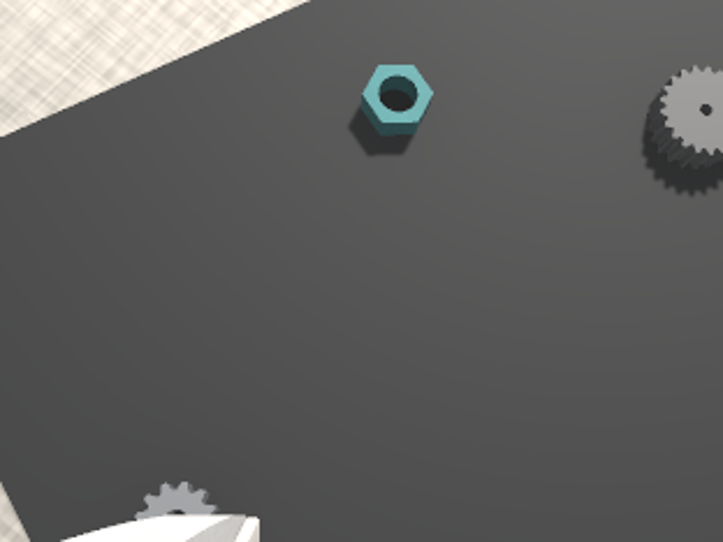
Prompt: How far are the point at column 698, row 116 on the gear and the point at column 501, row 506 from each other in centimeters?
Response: About 18.3 centimeters.

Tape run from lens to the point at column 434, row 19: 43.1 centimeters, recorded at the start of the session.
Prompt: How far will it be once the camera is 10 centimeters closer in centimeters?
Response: 33.1 centimeters.

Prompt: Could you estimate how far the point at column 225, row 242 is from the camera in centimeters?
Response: About 40 centimeters.

